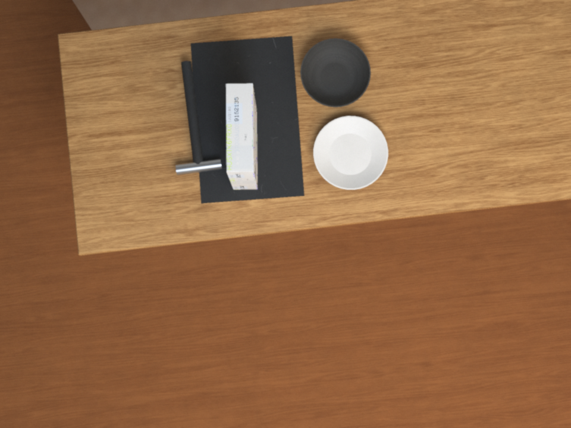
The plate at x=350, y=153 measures 0.18 m across.
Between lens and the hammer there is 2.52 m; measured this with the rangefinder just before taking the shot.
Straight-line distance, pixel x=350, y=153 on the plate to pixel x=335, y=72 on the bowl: 0.19 m.
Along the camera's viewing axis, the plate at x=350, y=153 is 2.53 m out.
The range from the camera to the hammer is 2.52 m.
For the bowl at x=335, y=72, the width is 0.16 m.
